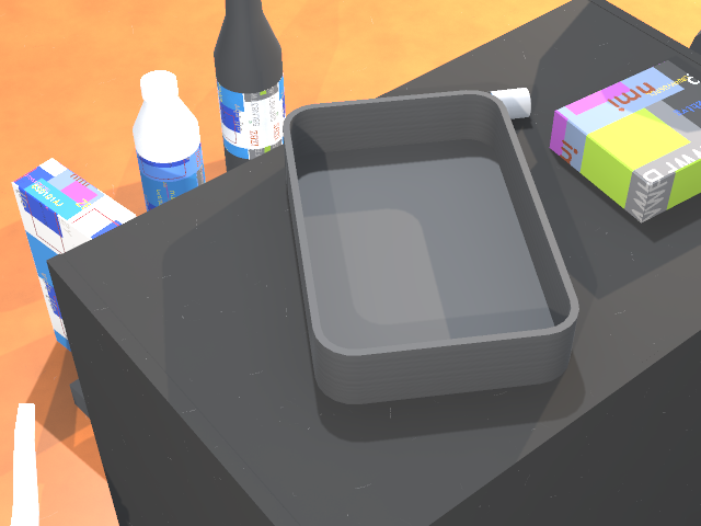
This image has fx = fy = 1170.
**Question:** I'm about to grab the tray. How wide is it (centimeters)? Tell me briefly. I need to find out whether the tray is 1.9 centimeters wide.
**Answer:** Probably around 13.1 centimeters.

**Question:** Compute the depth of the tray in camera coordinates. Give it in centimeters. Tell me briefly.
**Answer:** Somewhere near 64.3 centimeters.

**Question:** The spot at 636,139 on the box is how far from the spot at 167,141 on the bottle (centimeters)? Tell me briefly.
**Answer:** They're about 44.3 centimeters apart.

